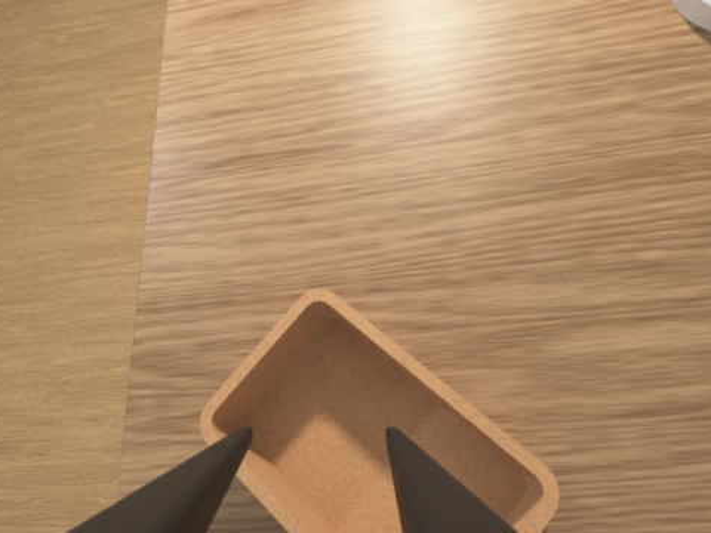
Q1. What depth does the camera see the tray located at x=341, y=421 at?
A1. 11.3in.

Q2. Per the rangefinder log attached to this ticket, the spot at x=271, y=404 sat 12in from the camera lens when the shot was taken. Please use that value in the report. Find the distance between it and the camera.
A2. 12in.

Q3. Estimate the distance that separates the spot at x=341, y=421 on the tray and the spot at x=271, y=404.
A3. 1.8in.

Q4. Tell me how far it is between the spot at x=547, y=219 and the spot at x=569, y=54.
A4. 5.4in.

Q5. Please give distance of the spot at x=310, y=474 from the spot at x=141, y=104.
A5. 56.2in.

